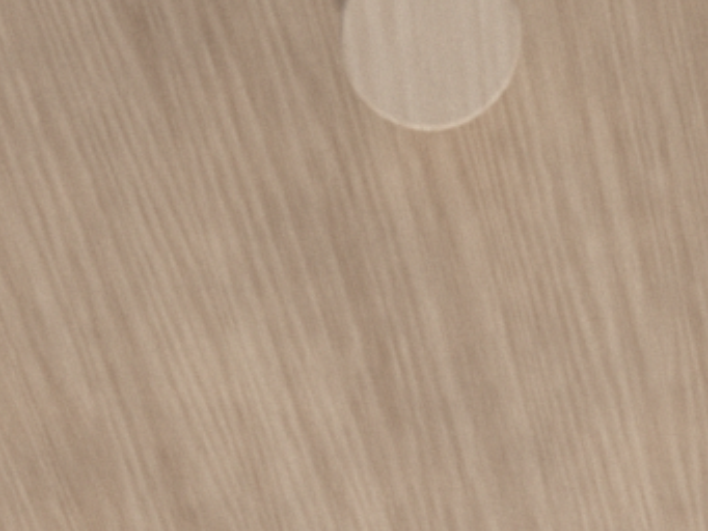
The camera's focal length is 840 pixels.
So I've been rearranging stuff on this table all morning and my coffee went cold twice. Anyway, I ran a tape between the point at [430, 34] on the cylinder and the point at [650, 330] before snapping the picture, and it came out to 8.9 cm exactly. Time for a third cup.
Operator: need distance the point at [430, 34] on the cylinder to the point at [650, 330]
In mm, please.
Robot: 89 millimetres.
